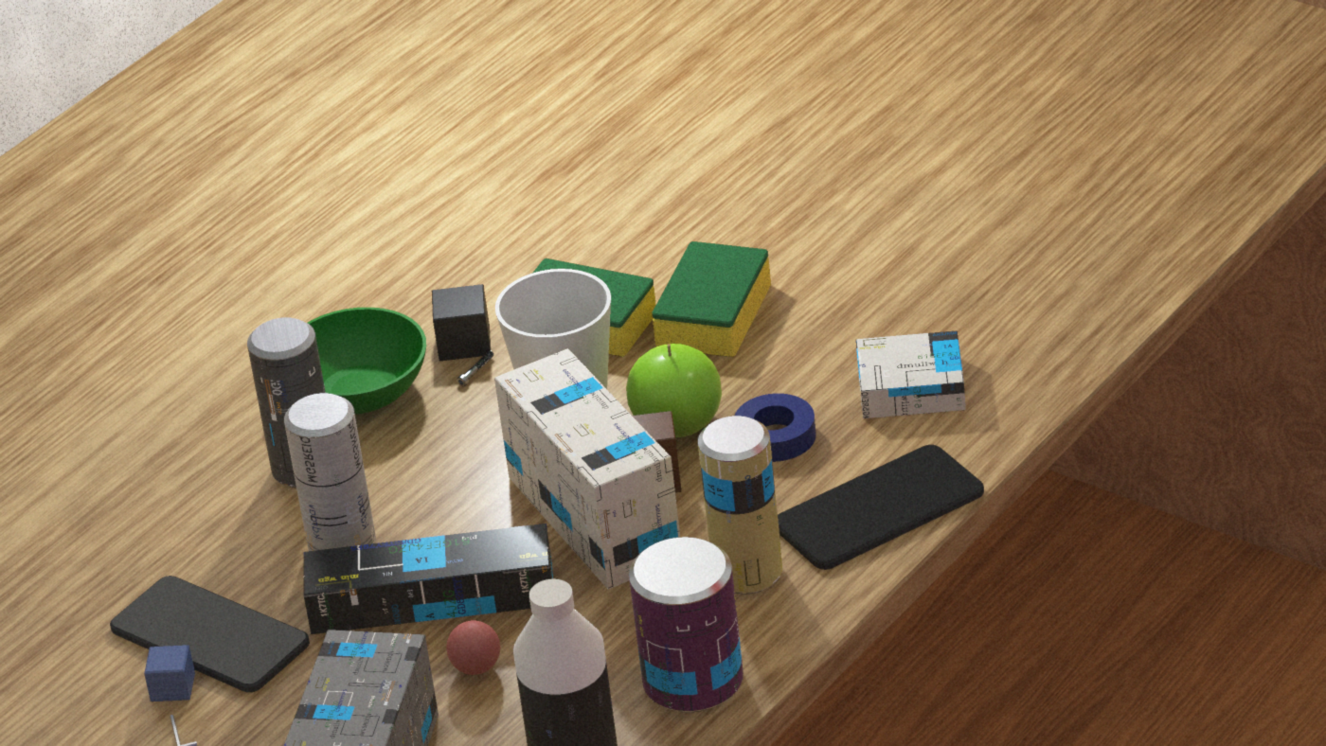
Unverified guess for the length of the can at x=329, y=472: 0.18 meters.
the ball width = 0.04 meters
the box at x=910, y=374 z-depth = 3.19 meters
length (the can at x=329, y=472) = 0.12 meters
